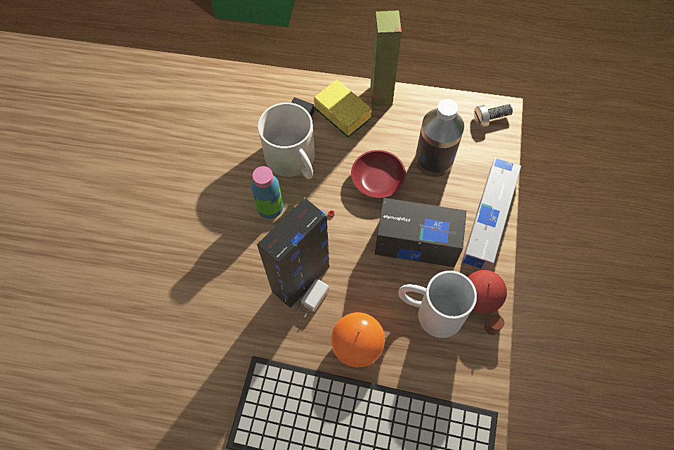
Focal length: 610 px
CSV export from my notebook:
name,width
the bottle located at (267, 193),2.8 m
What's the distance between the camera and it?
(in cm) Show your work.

2.8 m can't be right, so I'll go by the picture.
Actual size ≈ 4.1 cm
Edge pixels: (253, 195), (279, 189)
Size in the image = √((279 - 253)² + (195 - 189)²) = 27 px
Depth = focal length · actual size / size in the image = 610 · 4.1 / 27 = 92.6 cm
